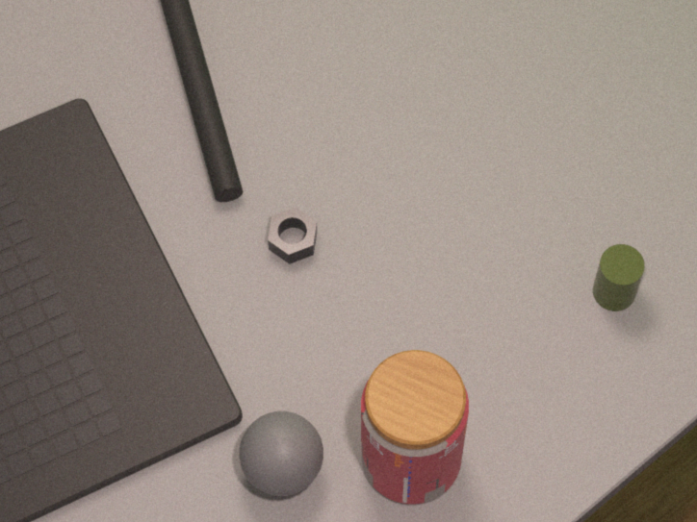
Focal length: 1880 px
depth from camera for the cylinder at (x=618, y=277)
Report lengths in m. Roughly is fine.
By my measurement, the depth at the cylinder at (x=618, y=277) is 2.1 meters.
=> 2.1 meters
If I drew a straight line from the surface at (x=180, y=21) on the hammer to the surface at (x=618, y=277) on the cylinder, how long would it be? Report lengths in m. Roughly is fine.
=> 0.6 meters
